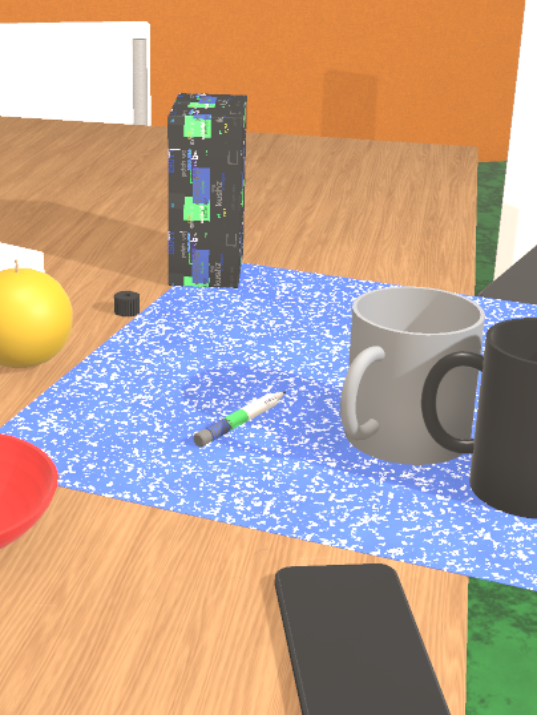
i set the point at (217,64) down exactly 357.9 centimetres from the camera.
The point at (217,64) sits 357.9 centimetres from the camera.
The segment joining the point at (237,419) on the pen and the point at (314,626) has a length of 20.4 centimetres.
